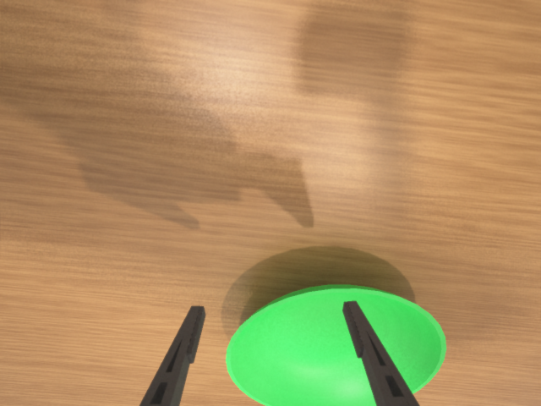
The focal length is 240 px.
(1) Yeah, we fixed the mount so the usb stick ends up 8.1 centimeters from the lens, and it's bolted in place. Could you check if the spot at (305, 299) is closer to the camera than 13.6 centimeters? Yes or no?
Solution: No
